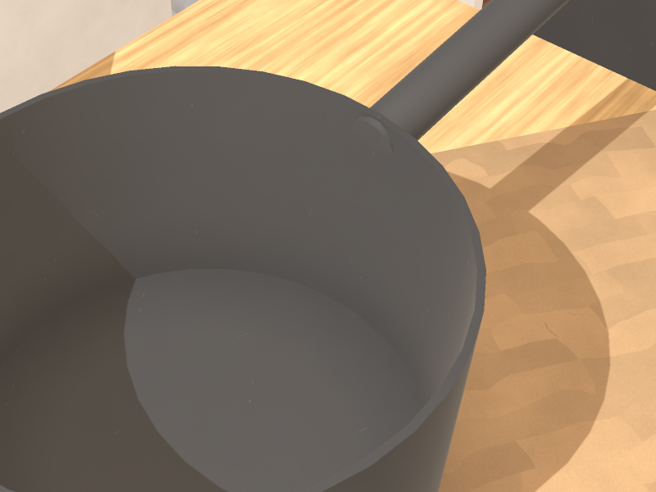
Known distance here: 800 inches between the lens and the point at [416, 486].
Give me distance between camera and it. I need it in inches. I think there's been a mix-up: it looks like 13.6 inches, not 800 inches.
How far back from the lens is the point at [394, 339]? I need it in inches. It's 18.3 inches away.
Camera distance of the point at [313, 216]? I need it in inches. Roughly 18.1 inches.
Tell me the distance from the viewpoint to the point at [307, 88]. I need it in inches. It's roughly 16.3 inches from the lens.
